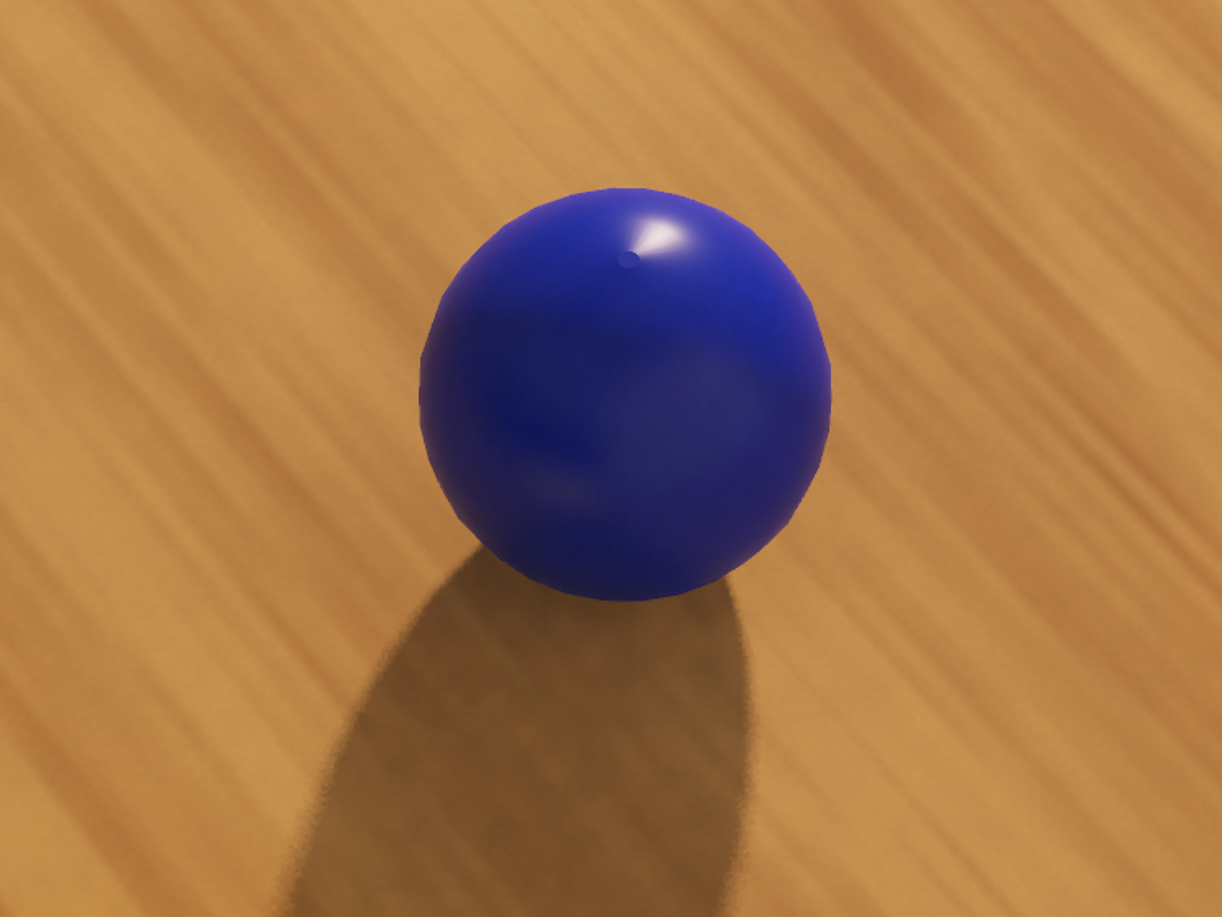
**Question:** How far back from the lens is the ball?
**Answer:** Approx. 47.5 centimetres

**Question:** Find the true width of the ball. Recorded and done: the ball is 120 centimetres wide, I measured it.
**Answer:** About 3.9 centimetres, going by the photo. Is 120 centimetres a typo?

